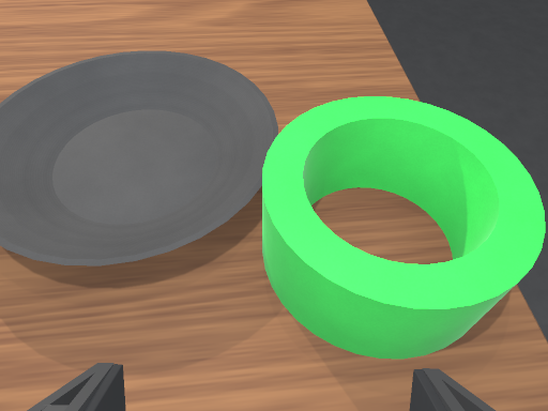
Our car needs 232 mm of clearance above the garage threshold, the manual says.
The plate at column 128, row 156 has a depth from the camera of 227 mm.
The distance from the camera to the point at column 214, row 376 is 159 mm.
